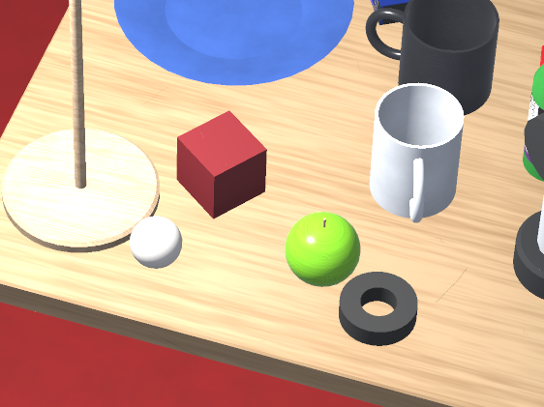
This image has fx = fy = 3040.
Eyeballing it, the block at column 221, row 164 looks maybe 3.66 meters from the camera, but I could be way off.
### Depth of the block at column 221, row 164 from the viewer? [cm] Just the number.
269

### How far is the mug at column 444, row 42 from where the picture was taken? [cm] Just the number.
285

